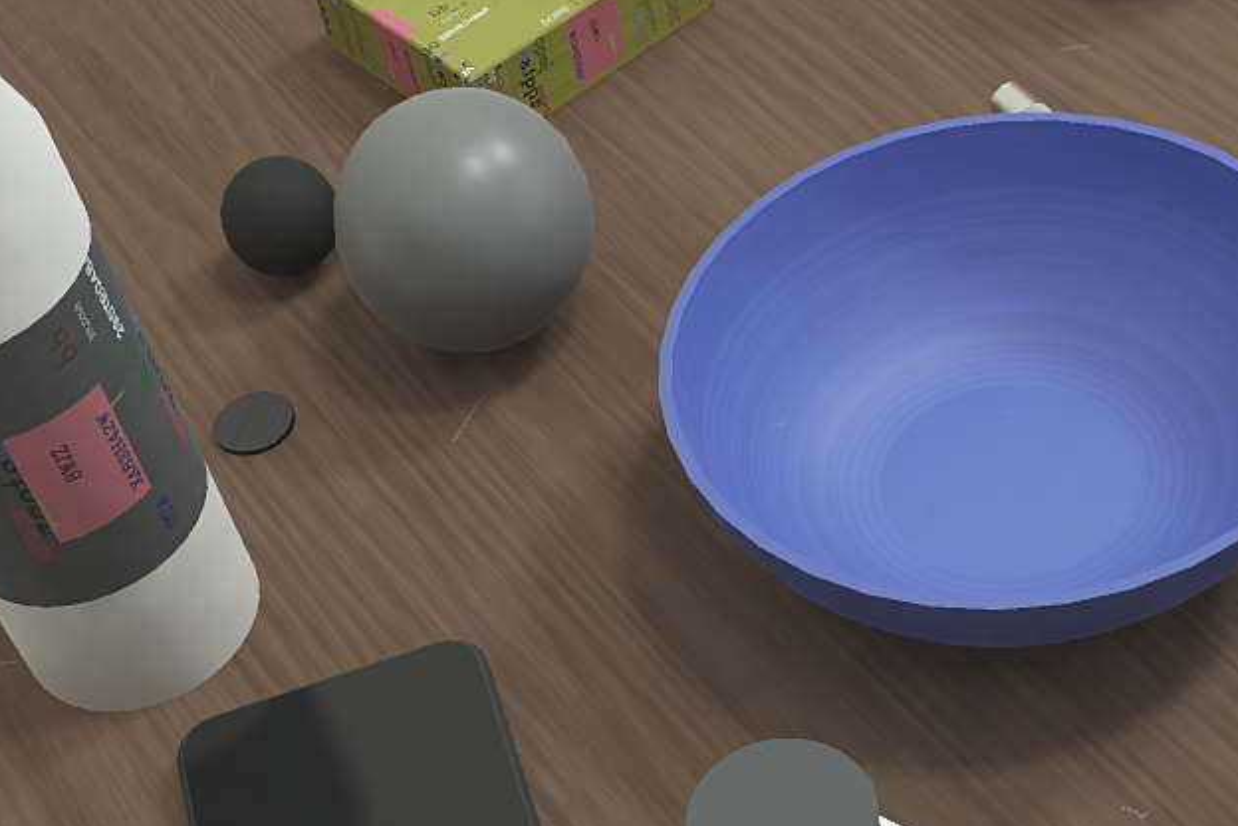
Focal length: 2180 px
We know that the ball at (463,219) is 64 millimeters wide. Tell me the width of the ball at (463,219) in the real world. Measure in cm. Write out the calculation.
True size ≈ 6.4 cm (your figure)
So the width is 6.4 cm.
